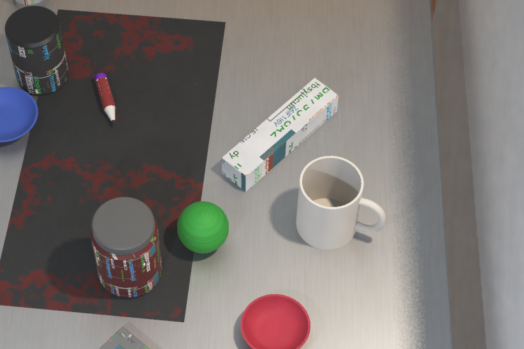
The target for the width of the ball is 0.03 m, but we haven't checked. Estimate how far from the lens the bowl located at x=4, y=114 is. 1.68 m
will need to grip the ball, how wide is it 0.06 m
